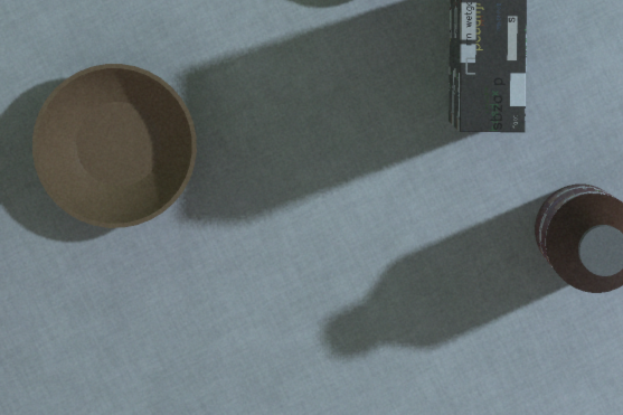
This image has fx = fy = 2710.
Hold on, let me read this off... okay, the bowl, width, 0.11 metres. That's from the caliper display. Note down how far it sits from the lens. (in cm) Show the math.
True size ~ 11.0 cm, as given
Endpoints: (32, 145), (196, 145)
Apparent size = 196 - 32 = 164 px
Distance = focal length * true size / apparent size = 2710 * 11.0 / 164 = 181.8 cm
